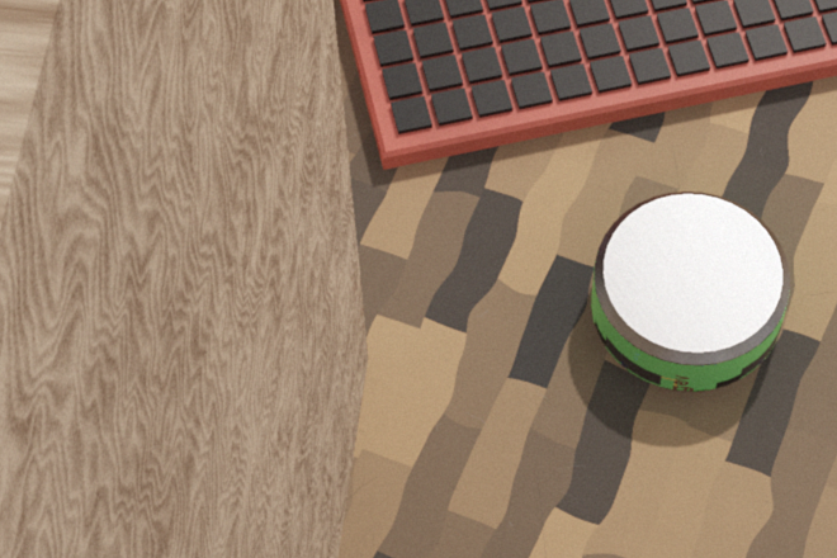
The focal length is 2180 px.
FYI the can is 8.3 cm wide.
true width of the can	8.3 cm
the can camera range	93.6 cm
